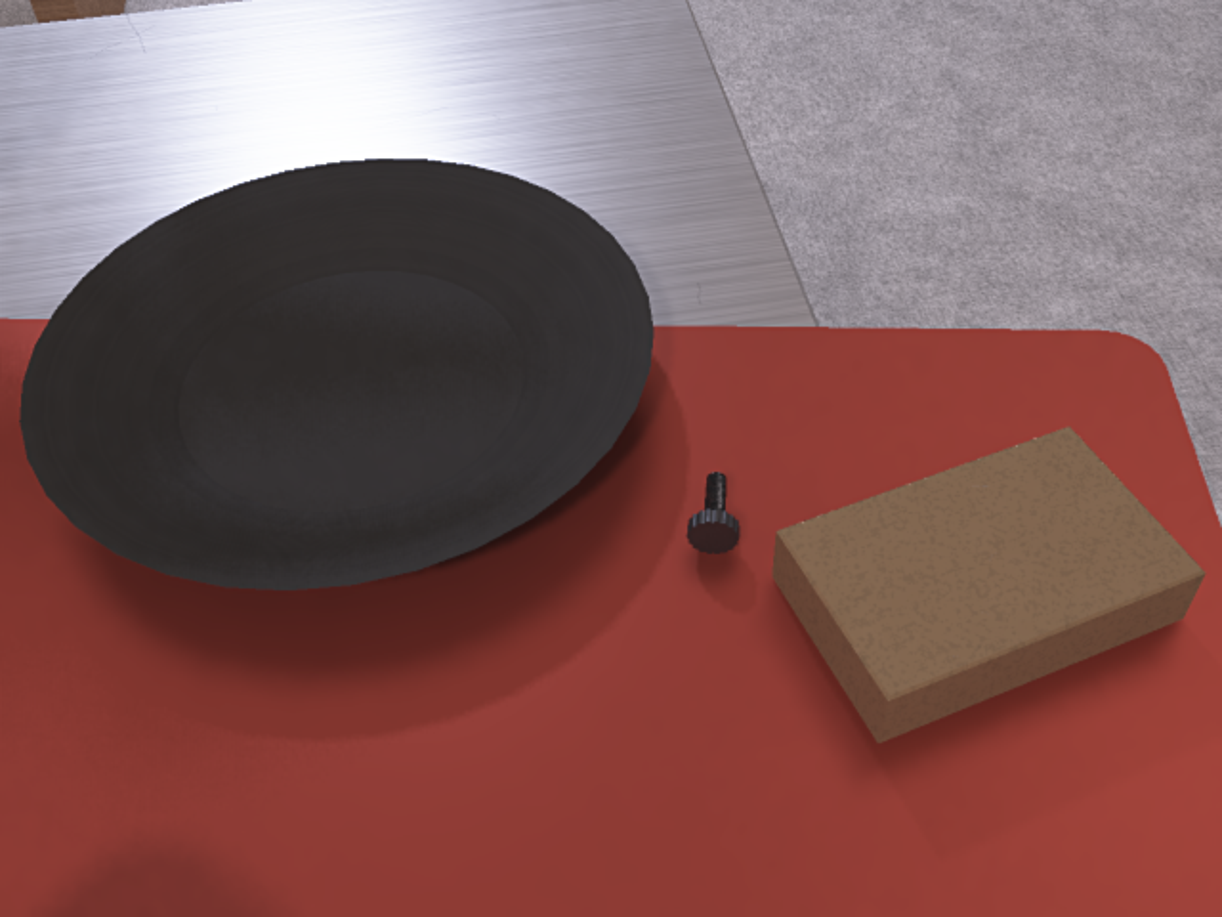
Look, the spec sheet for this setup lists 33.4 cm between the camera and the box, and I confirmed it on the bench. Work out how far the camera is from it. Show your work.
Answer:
Distance from the camera = 33.4 cm (from the question)
So the depth is 33.4 cm.
